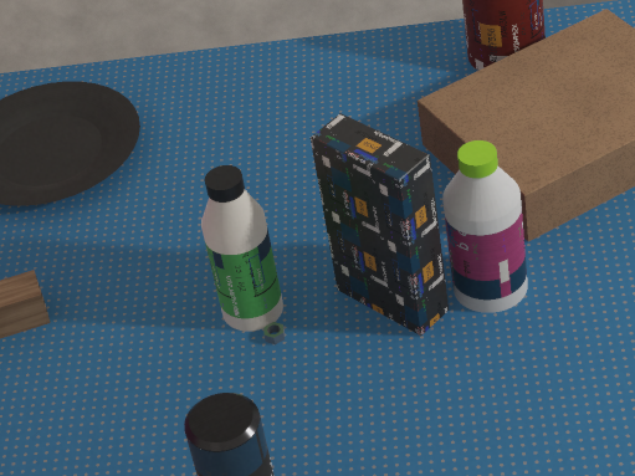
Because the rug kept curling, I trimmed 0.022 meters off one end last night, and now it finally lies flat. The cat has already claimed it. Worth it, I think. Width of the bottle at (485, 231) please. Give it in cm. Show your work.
Distance from the camera ~ 137.5 cm
Edges: (447, 230), (522, 222)
Apparent size = sqrt((522 - 447)**2 + (230 - 222)**2) = 75 px
Focal length ~ 1740 px
Actual size = distance from the camera * apparent size / focal length = 137.5 * 75 / 1740 = 5.9 cm
